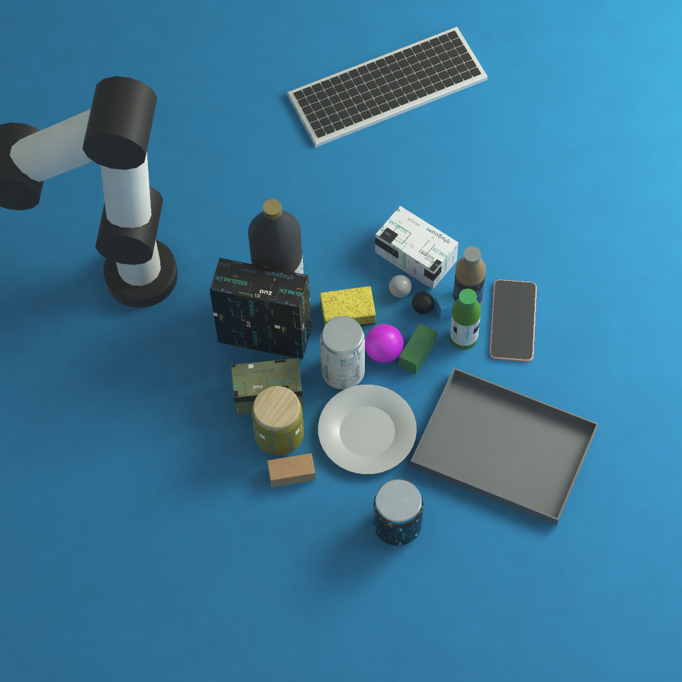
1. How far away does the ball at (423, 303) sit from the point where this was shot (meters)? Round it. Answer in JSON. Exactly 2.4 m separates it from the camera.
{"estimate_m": 2.4}
